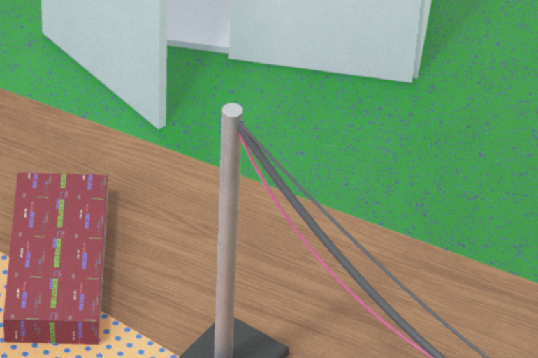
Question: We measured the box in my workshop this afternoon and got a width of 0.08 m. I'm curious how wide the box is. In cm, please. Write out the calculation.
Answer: Physical size: about 8.0 cm (your figure)
There's nothing to calculate: the width is 8.0 cm.
